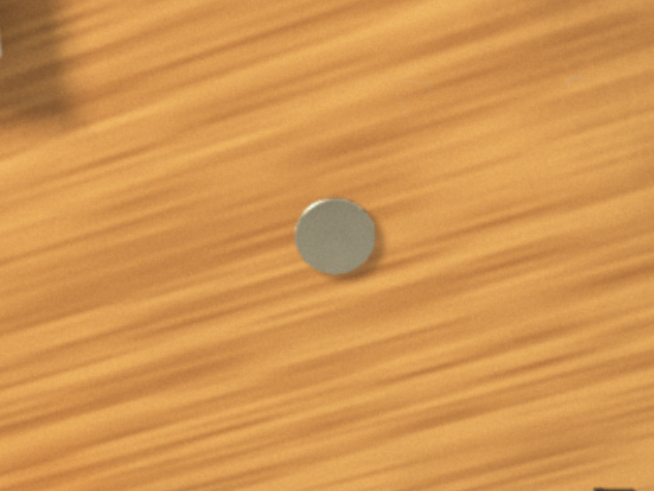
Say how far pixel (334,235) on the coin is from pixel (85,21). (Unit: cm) Approximately 8.4 centimetres.
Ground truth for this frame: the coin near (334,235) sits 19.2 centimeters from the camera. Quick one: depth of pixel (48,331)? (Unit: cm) Approximately 20.6 centimetres.
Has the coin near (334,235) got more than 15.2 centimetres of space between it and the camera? Yes.
